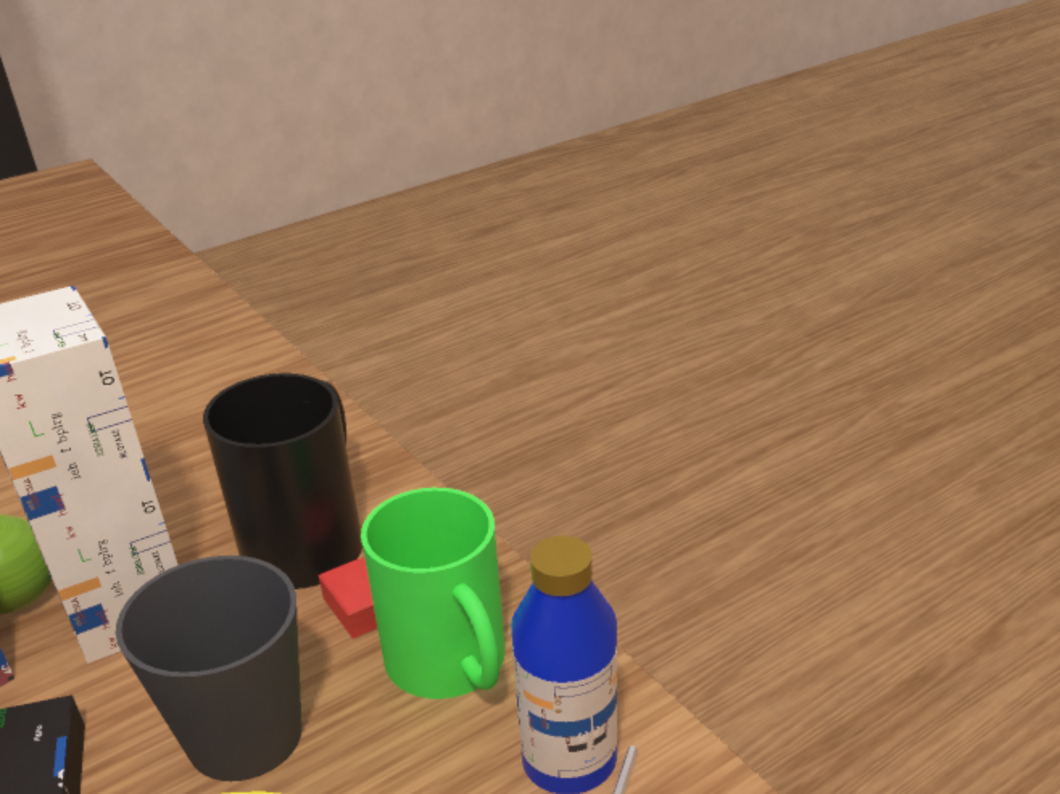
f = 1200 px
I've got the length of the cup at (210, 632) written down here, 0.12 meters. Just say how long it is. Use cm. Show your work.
Real size = 12.0 cm (your figure)
No estimate is needed, so the answer is 12.0 cm.
